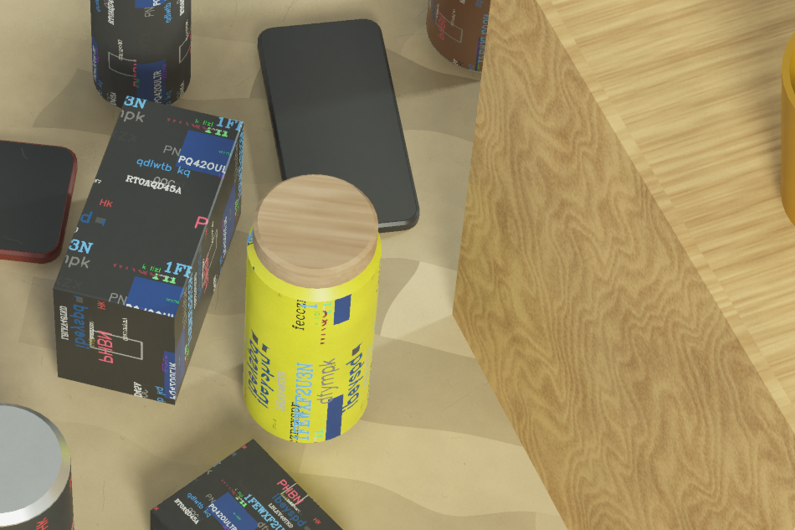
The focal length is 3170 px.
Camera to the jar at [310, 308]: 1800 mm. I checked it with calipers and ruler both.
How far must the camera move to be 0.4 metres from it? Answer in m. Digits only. 1.4
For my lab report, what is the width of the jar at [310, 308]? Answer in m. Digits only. 0.08
